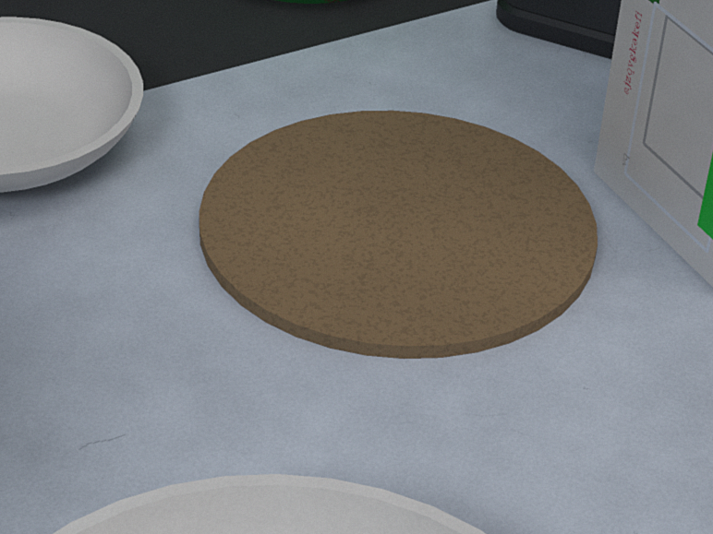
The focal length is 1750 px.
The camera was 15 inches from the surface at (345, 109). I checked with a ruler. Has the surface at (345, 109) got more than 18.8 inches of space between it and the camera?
no

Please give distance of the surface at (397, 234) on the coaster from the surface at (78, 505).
3.6 inches

